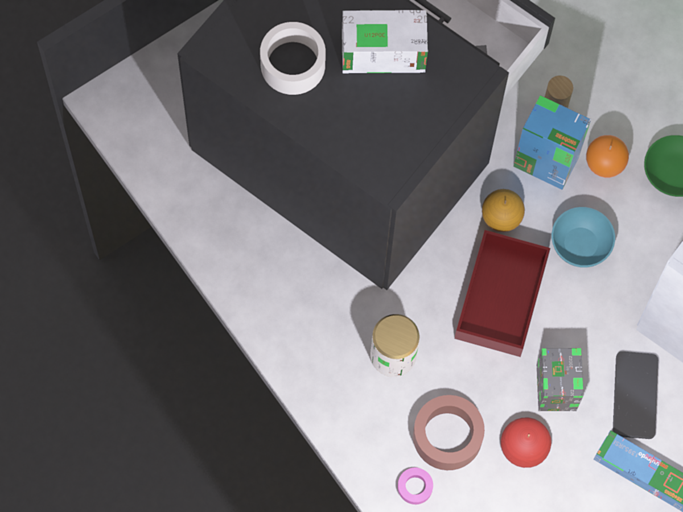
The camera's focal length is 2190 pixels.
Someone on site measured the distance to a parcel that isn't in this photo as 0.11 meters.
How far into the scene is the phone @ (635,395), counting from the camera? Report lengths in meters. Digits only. 3.51
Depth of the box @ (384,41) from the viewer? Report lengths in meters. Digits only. 3.23
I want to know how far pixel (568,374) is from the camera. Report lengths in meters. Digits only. 3.43
